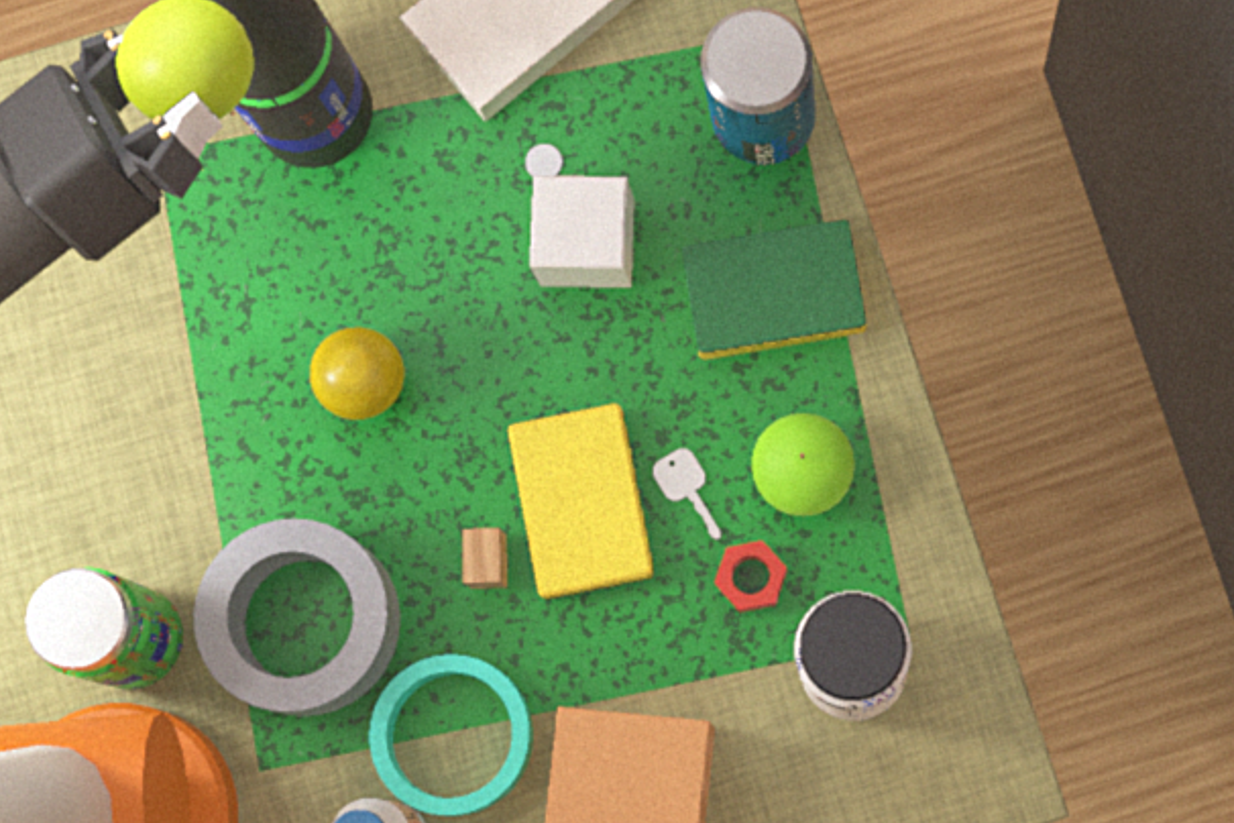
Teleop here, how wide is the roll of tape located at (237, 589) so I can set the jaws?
roughly 12cm
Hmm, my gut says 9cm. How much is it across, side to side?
roughly 12cm
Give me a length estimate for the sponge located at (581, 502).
roughly 11cm
